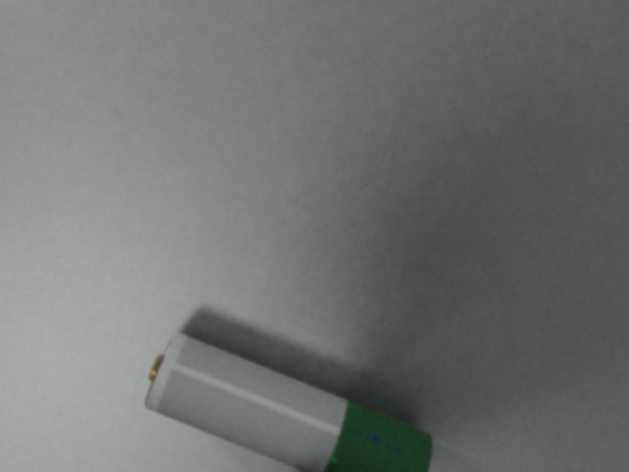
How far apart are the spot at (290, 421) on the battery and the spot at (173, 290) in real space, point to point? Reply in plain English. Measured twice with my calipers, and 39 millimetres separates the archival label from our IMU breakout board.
The spot at (290, 421) on the battery and the spot at (173, 290) are 33 millimetres apart.
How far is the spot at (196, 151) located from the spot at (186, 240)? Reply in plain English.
Measured point to point, the spot at (196, 151) and the spot at (186, 240) are 17 millimetres apart.
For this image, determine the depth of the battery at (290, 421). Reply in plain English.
The z-distance from the camera to the battery at (290, 421) is 134 millimetres.
